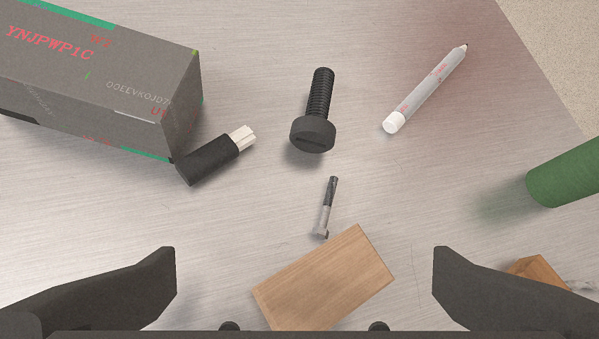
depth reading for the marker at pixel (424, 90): 10.3 inches
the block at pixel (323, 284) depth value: 6.9 inches
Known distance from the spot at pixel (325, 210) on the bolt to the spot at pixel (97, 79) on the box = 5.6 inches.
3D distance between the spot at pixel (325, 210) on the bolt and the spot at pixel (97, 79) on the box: 5.6 inches
